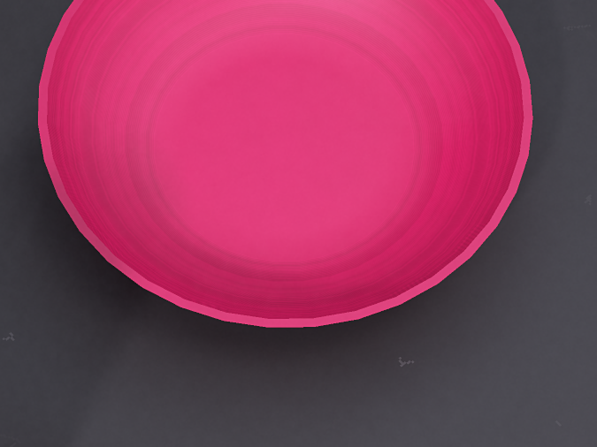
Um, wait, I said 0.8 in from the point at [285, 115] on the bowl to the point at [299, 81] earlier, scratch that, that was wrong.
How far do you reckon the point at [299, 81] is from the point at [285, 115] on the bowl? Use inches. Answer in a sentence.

I'd say 0.6 in.

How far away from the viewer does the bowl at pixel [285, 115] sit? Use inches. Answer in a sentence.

The camera is 29.7 in from the bowl at pixel [285, 115].

